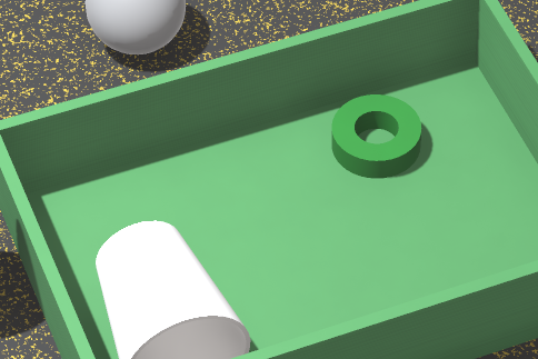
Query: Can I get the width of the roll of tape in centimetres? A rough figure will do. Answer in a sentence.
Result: The span of the roll of tape from edge to edge is 6 cm.
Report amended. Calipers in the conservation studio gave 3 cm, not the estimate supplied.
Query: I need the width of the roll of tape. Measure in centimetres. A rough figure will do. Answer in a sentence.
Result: The span of the roll of tape from edge to edge is 3 cm.
